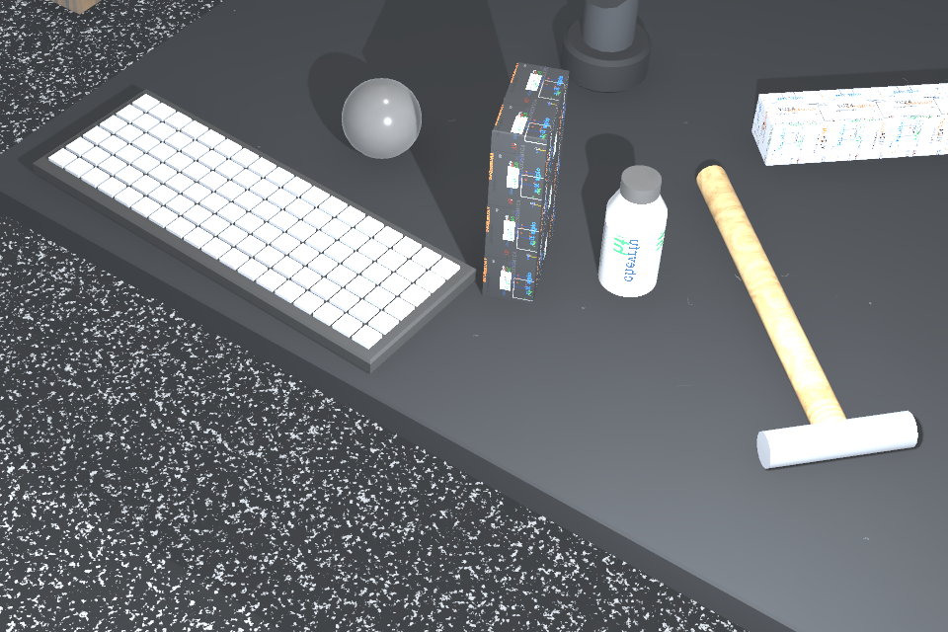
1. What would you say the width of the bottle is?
Approx. 0.05 m.
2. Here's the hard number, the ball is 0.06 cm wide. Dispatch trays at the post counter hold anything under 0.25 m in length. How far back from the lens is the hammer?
Approx. 1.21 m.
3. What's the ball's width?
It looks closer to 0.06 m, so I'd double-check that 0.06 cm.
